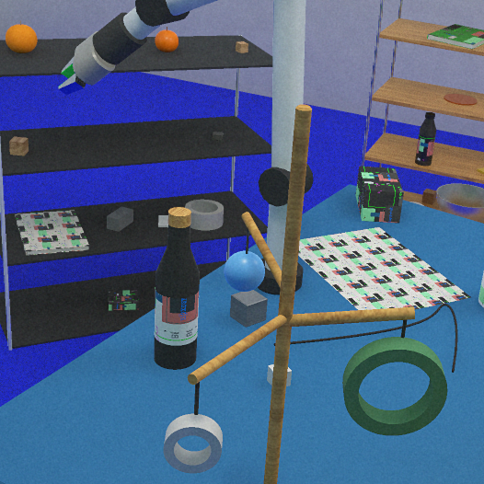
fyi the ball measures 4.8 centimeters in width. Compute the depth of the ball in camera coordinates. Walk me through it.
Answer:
Real span = 4.8 cm, as given
Endpoints: (224, 271), (264, 271)
Span in the image = 264 - 224 = 40 px
Focal length ~ 950 px
Distance from the camera = focal length * real span / span in the image = 950 * 4.8 / 40 = 114.0 cm
